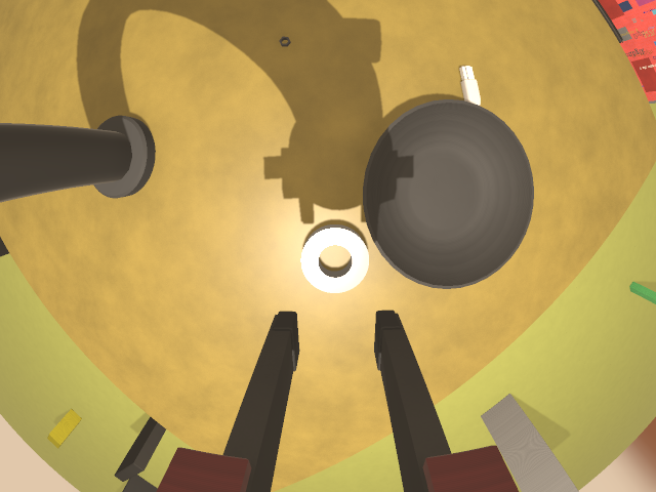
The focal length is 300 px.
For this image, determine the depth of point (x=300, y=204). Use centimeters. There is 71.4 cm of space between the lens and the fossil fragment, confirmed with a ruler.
29.1

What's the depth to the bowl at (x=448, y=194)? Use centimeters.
28.4

